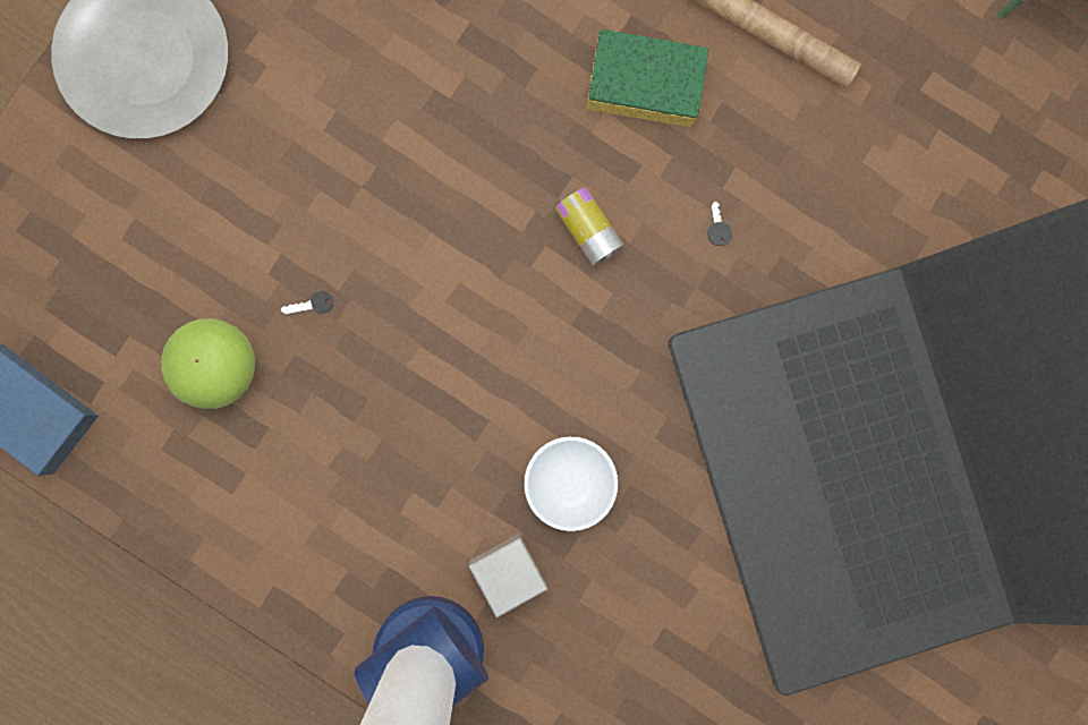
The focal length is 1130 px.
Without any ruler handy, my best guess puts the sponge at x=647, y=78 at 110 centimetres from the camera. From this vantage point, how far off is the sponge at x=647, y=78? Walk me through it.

Actual size ≈ 9.6 cm
Edges: (593, 68), (701, 87)
Apparent size = √((701 - 593)² + (87 - 68)²) = 110 px
Depth = focal length × actual size / apparent size = 1130 × 9.6 / 110 = 98.6 cm
